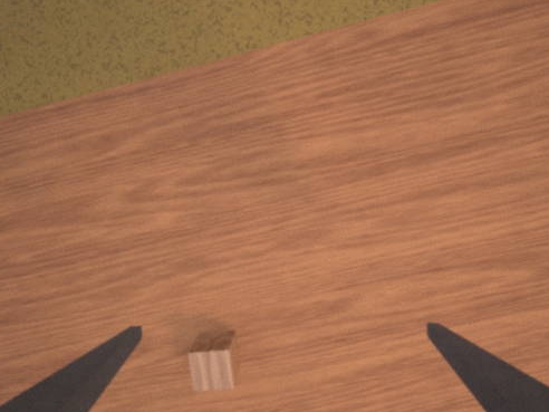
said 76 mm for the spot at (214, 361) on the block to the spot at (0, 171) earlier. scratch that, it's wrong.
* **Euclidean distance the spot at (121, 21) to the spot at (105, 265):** 124 mm.
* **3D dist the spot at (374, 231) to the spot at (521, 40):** 113 mm.
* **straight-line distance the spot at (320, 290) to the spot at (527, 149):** 123 mm.
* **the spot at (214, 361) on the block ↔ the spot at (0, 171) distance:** 148 mm.
